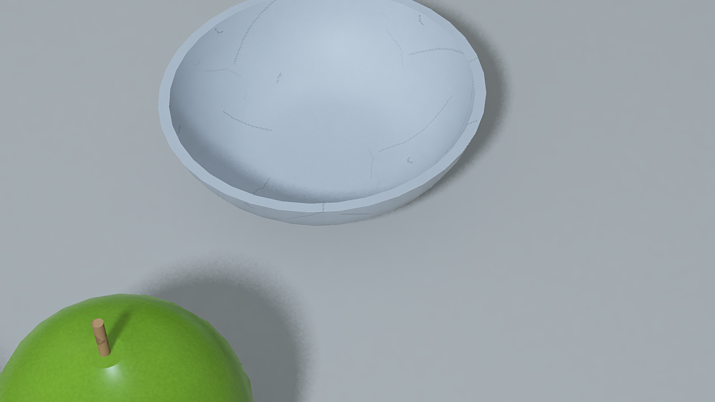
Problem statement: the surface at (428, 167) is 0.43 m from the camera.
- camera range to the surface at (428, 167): 0.43 m.
